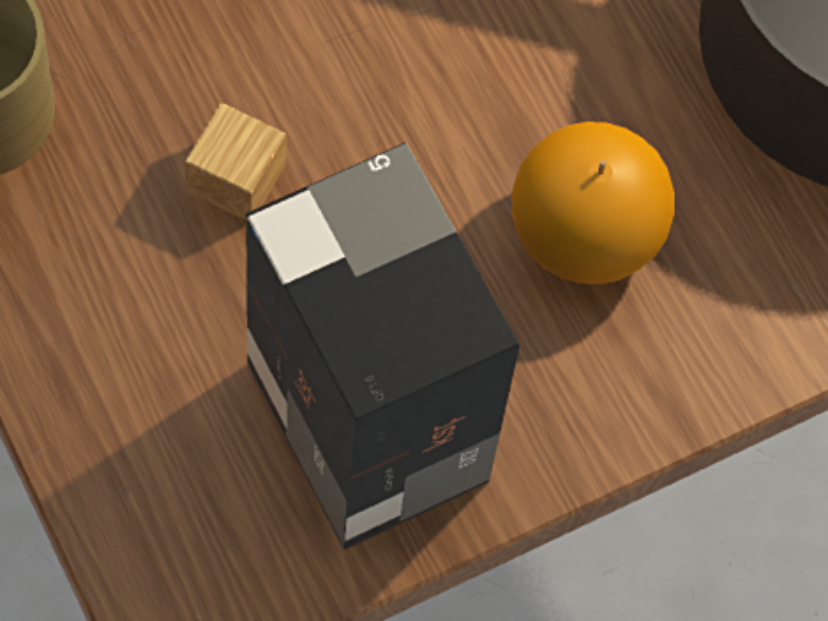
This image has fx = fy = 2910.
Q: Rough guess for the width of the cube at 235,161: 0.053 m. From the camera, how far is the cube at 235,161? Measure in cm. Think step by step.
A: True span ≈ 4.0 cm
Edges: (196, 142), (274, 181)
Apparent span = √((274 - 196)² + (181 - 142)²) = 87 px
Depth = focal length × true span / apparent span = 2910 × 4.0 / 87 = 133.8 cm
